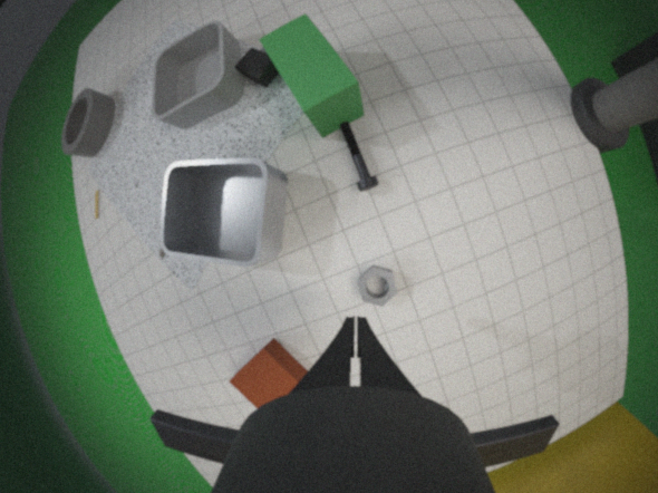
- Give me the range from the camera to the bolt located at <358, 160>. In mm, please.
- Approx. 230 mm.
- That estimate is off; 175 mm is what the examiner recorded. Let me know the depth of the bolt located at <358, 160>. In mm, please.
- 175 mm.
